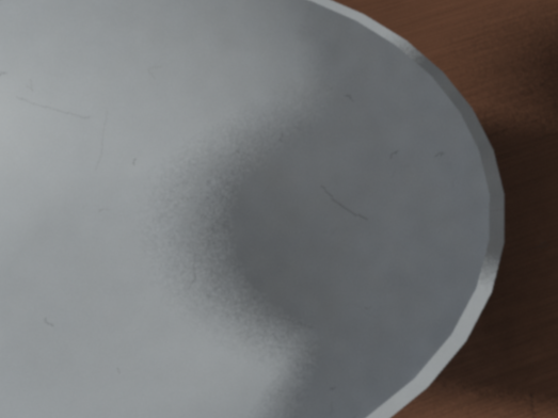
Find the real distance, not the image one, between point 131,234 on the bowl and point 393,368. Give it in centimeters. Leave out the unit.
7.8
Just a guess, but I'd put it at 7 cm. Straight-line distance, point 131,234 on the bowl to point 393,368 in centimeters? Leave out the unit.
7.8
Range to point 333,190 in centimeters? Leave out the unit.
33.2
